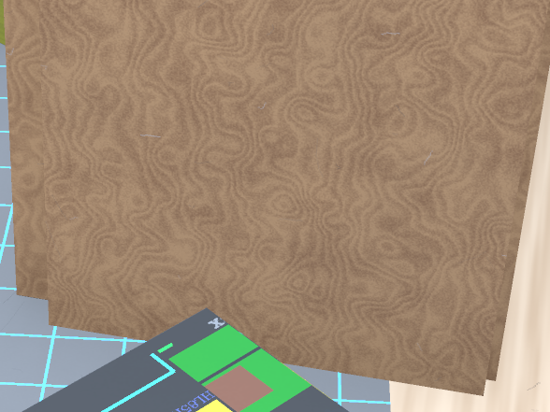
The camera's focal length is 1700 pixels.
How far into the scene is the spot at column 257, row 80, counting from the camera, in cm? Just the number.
51.7
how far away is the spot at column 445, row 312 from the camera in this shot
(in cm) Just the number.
55.6
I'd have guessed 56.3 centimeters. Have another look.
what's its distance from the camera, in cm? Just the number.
55.6
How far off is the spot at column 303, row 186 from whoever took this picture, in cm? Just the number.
53.7
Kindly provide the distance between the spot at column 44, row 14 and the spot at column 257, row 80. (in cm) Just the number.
6.8
